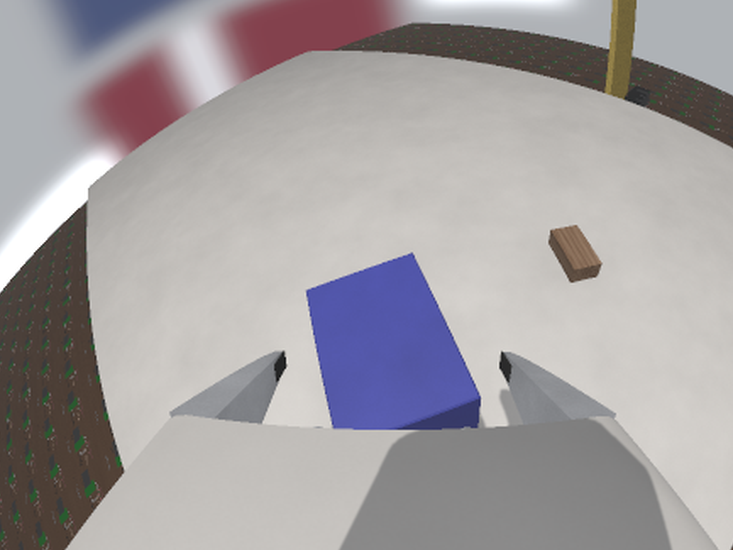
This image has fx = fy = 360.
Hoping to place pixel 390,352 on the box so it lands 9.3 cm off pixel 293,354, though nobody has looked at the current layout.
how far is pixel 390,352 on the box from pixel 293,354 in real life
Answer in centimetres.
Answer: Somewhere around 12.1 cm.
